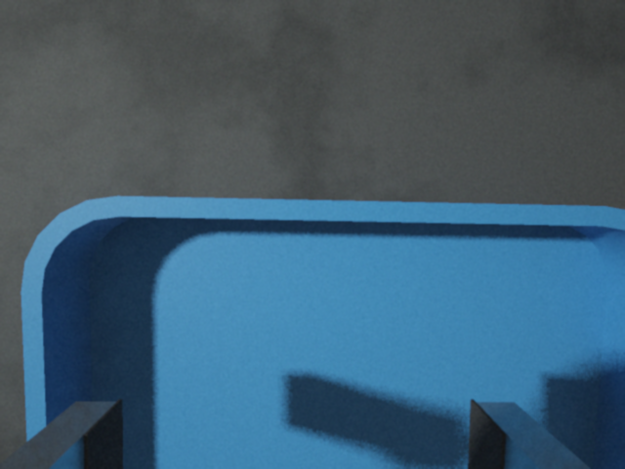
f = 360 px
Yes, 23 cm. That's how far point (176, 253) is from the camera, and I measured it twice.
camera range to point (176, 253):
23 cm
